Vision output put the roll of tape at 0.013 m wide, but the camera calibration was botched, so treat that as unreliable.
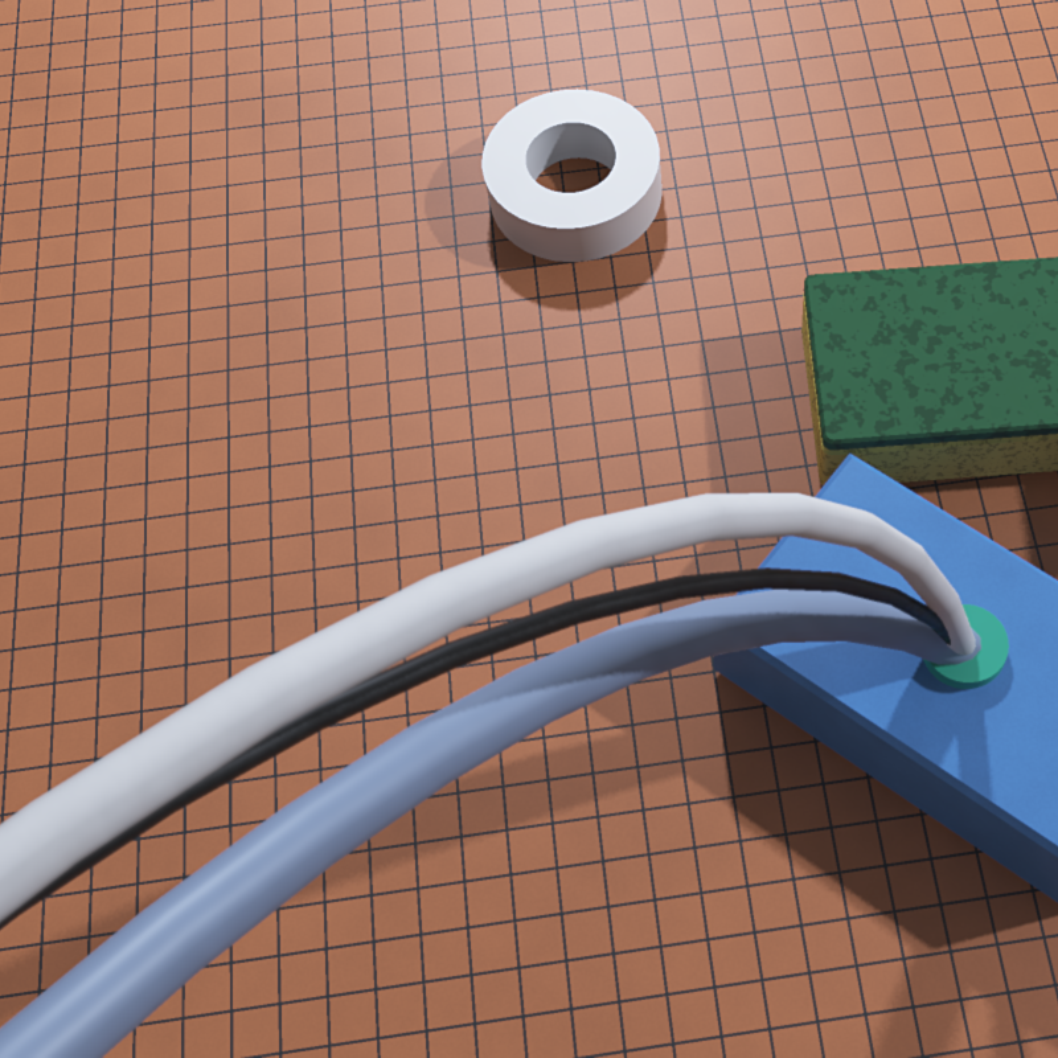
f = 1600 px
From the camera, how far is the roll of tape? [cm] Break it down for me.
Physical span ≈ 6.1 cm
Opposite edges: (486, 181), (660, 170)
Span in pixels = sqrt((660 - 486)^2 + (181 - 170)^2) = 174 px
Depth = focal length * physical span / span in pixels = 1600 * 6.1 / 174 = 56.1 cm
